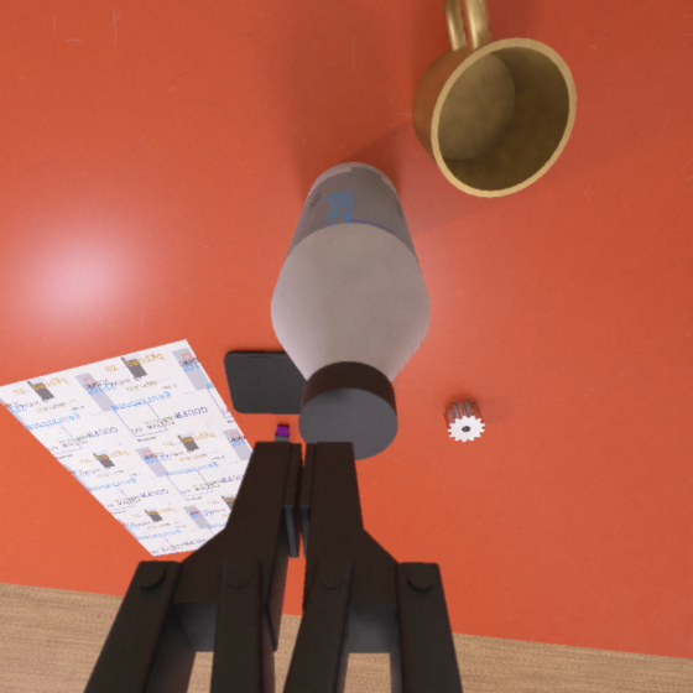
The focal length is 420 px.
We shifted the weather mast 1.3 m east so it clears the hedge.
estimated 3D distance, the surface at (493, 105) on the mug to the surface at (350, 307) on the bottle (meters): 0.198
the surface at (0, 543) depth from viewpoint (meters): 0.554
